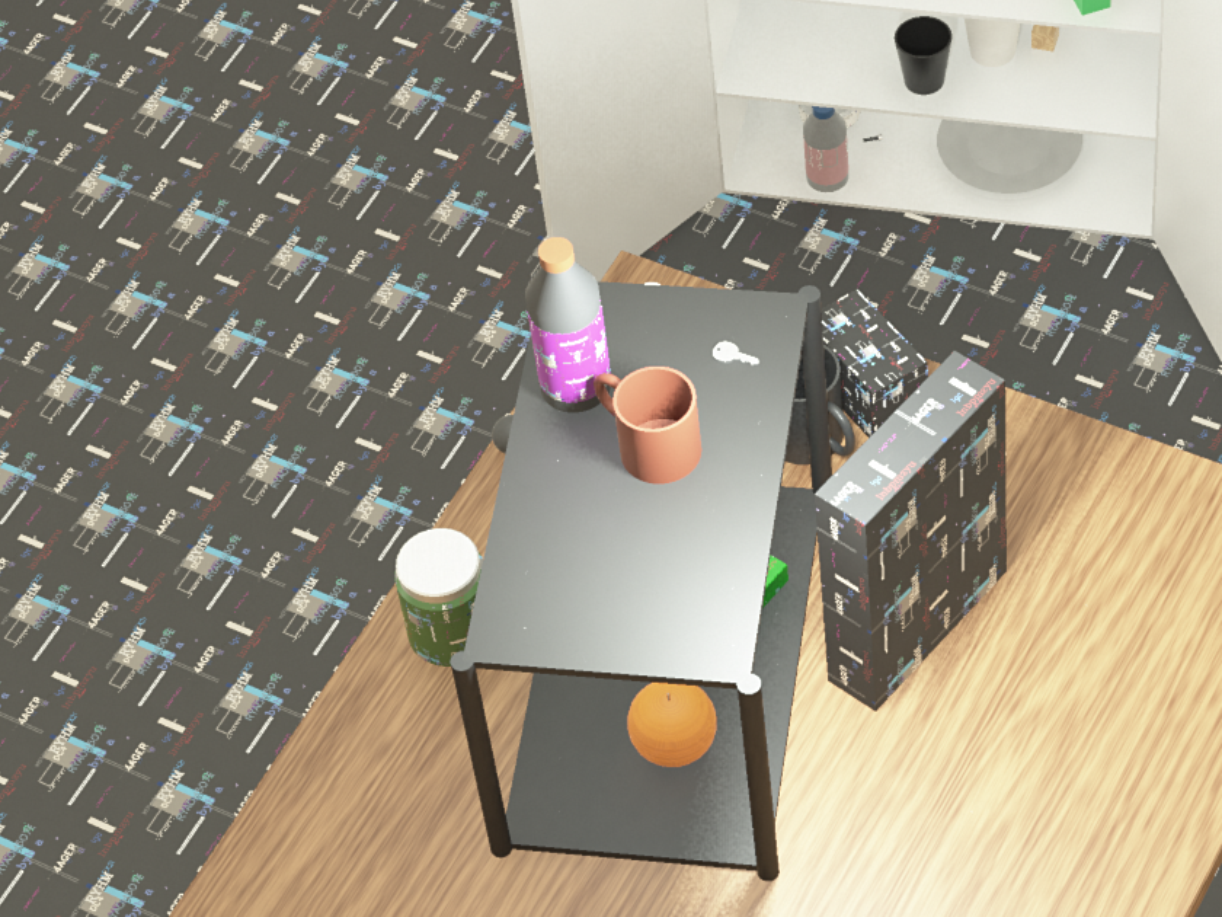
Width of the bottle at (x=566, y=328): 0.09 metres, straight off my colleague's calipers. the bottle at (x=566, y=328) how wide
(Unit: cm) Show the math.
Physical span ~ 9.0 cm (as stated)
There's nothing to calculate: the width is 9.0 cm.
